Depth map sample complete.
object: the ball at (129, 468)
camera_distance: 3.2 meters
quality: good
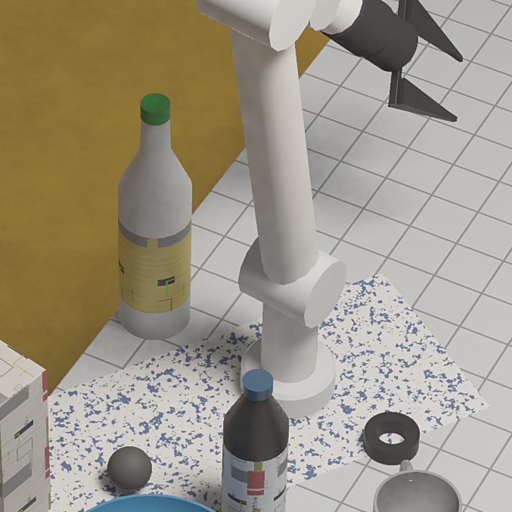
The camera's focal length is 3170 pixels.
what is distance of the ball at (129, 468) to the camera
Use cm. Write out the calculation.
Depth = 320.0 cm, as given
No estimate is needed, so the answer is 320.0 cm.
